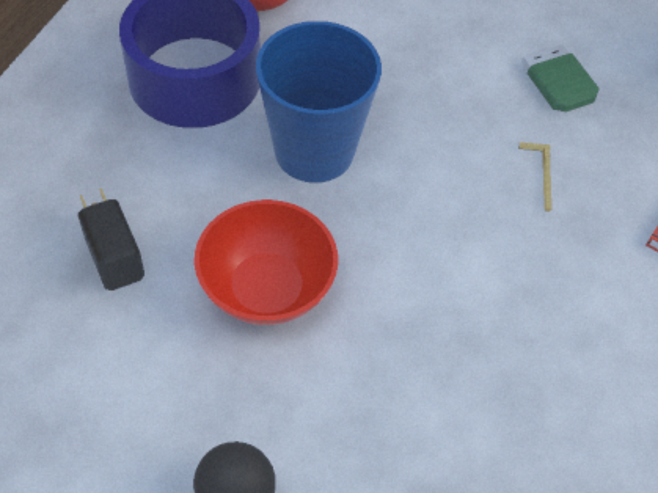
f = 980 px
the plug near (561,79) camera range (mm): 697
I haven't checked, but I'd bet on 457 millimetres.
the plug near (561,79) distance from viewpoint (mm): 697
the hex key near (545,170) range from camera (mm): 658
